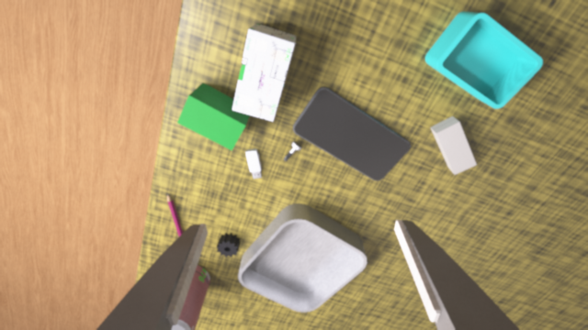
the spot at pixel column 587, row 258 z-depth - 51.1 cm
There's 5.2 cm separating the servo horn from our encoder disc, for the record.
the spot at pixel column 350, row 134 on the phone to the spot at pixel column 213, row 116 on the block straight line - 17.4 cm
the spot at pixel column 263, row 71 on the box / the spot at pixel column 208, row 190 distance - 22 cm
